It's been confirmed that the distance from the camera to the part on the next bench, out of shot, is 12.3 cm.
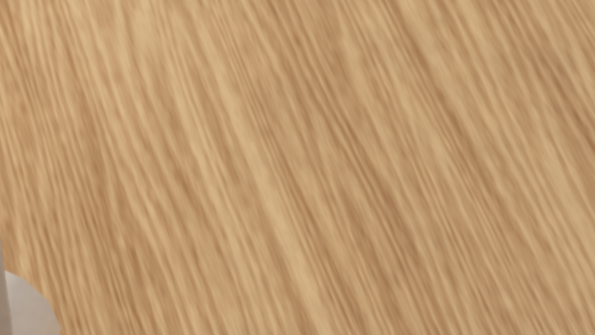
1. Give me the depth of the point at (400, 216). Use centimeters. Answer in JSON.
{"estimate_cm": 148.4}
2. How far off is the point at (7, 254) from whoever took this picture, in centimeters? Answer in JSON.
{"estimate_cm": 147.1}
